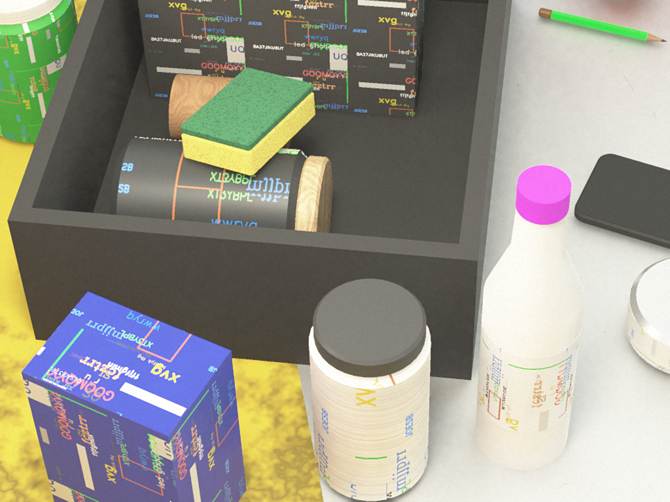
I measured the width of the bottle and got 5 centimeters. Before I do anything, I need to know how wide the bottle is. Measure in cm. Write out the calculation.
True size ≈ 5.0 cm (as stated)
No estimate is needed, so the answer is 5.0 cm.
